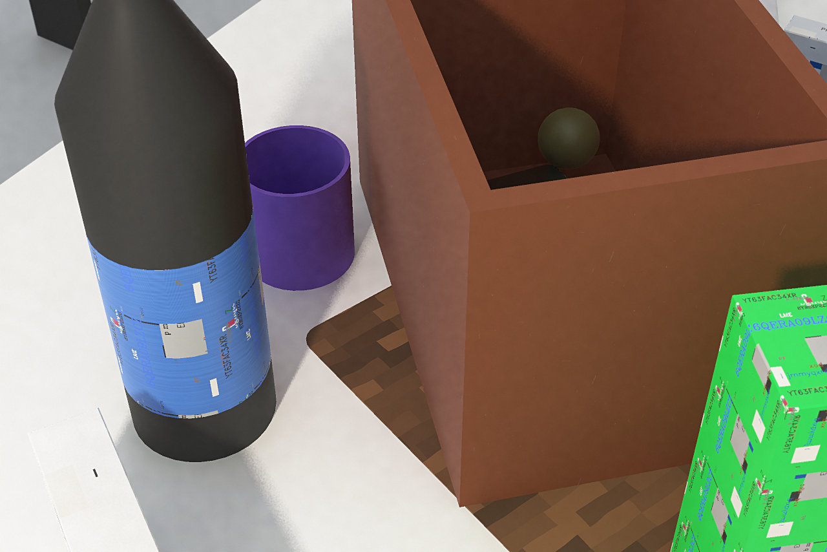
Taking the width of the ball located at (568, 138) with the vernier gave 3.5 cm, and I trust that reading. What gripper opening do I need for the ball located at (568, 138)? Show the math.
Physical size = 3.5 cm (your figure)
Answer: 3.5 cm
